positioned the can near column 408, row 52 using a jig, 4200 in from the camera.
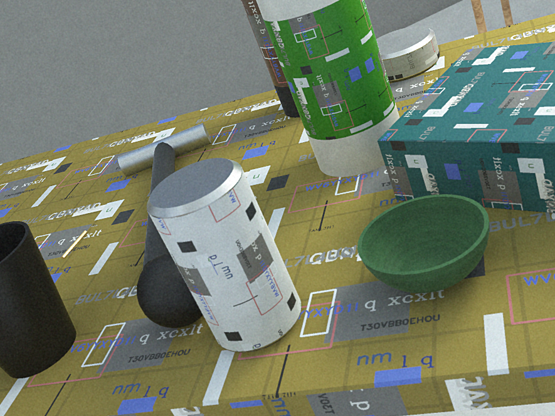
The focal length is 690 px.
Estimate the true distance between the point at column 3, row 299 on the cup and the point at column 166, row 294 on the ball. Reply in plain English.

Approximately 4.8 in.

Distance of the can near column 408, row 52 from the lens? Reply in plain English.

That 4200 in doesn't fit this picture. I'd estimate 29.9 in.

